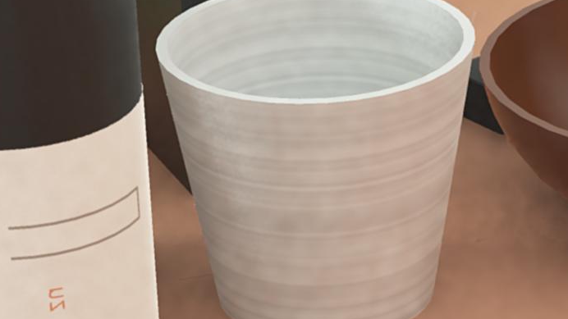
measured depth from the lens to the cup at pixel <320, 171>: 0.794 m
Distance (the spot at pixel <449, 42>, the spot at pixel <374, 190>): 0.058 m
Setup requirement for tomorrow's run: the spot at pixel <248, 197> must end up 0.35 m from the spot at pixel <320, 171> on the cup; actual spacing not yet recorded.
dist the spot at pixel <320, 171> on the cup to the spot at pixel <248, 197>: 0.023 m
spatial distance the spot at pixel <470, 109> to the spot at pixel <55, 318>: 0.291 m
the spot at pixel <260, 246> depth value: 0.812 m
